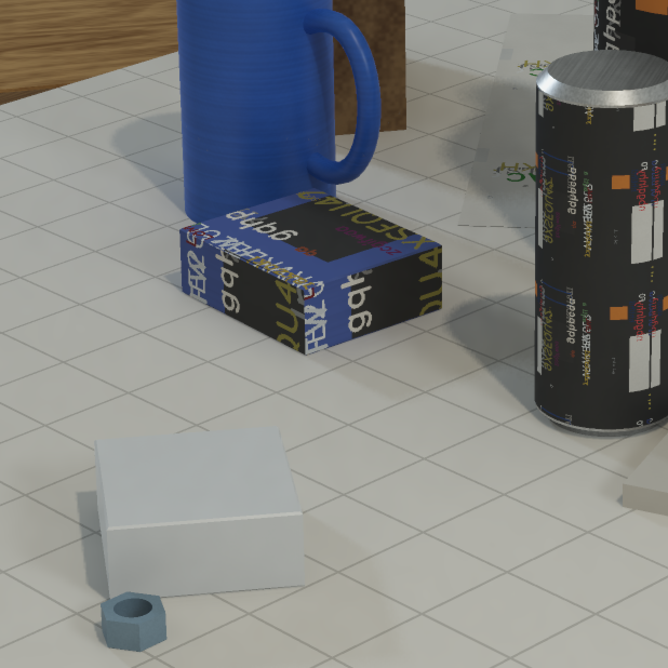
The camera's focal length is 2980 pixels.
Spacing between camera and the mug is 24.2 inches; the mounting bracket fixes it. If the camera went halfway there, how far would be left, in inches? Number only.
12.1

